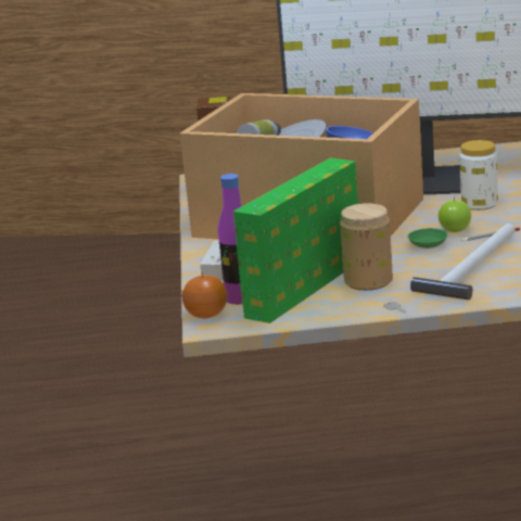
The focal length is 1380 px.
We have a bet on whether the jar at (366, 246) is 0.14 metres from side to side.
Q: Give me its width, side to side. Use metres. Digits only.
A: 0.09
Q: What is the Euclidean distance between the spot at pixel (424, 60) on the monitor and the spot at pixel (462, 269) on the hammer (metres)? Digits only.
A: 0.62
